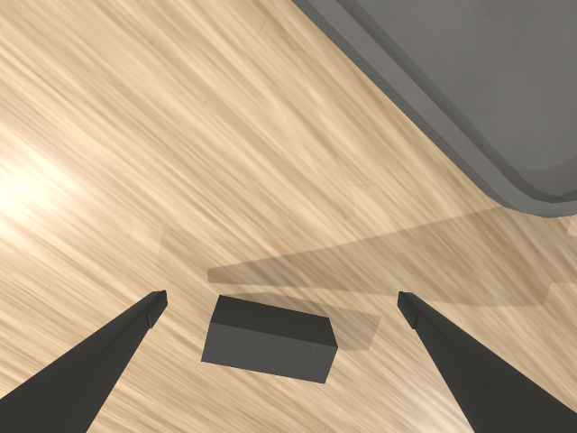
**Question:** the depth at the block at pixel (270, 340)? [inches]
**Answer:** about 5.2 in

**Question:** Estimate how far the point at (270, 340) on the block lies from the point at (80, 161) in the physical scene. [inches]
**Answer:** about 4.7 in

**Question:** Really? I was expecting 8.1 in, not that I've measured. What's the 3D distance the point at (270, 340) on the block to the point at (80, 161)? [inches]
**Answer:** about 4.7 in

